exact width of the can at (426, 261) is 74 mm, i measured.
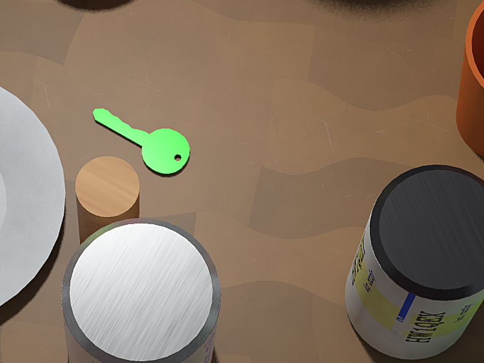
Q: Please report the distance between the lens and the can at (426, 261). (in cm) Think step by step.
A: True size ≈ 7.4 cm (as stated)
Endpoints: (366, 225), (483, 298)
Size in the image = √((483 - 366)² + (298 - 225)²) = 138 px
Focal length ≈ 1980 px
Depth = focal length · true size / size in the image = 1980 · 7.4 / 138 = 106.2 cm
